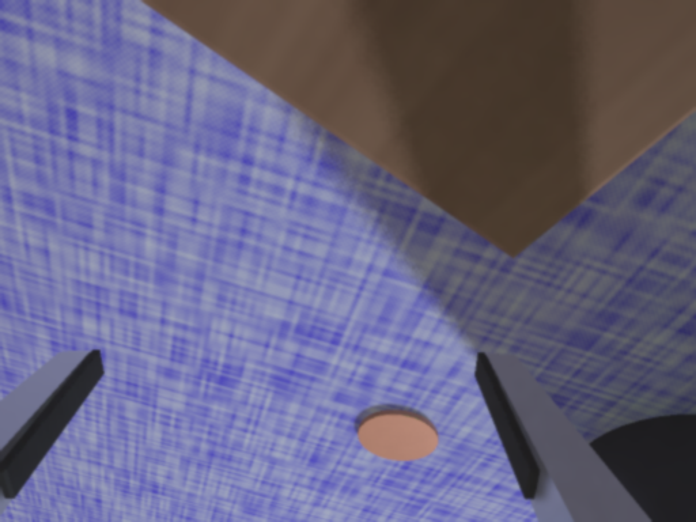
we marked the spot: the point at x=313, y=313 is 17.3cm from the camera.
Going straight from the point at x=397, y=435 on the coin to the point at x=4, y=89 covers 17.3cm.
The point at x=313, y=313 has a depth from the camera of 17.3cm.
